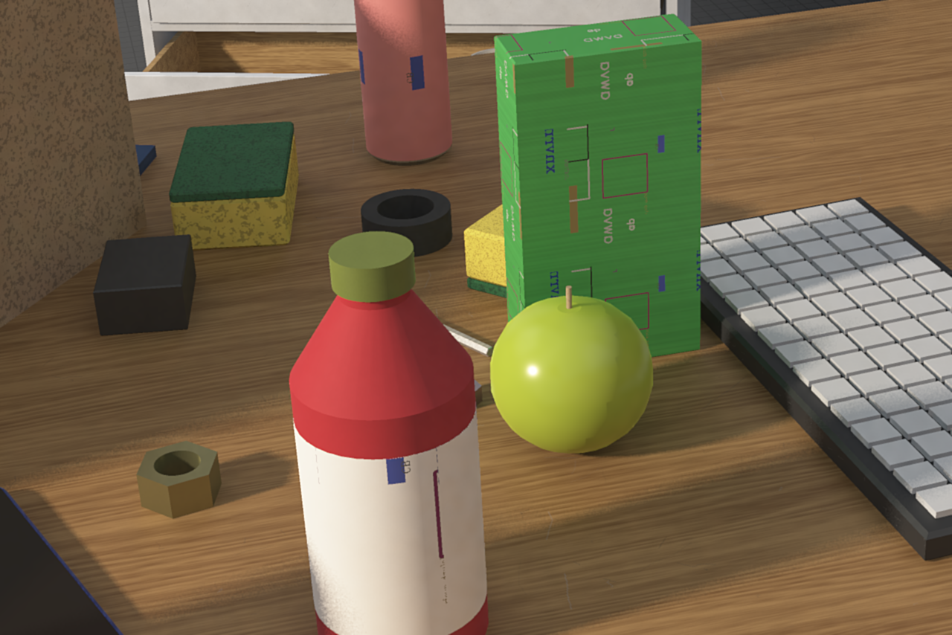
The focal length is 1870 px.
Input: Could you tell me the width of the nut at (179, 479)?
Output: The true width of the nut at (179, 479) is 35 mm.
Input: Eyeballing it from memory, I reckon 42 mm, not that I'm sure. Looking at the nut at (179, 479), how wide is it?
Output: The nut at (179, 479) has a width of 35 mm.
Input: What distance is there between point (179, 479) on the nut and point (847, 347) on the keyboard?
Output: The segment joining point (179, 479) on the nut and point (847, 347) on the keyboard has a length of 316 mm.
